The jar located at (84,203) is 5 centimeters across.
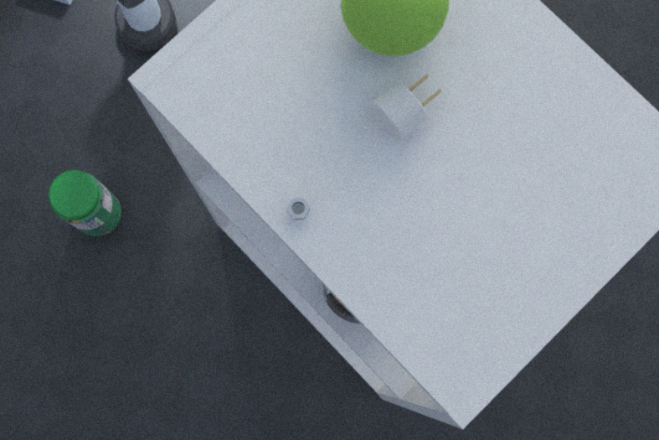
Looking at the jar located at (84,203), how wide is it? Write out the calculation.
Physical size = 5.0 cm (from the question)
There's nothing to calculate: the width is 5.0 cm.
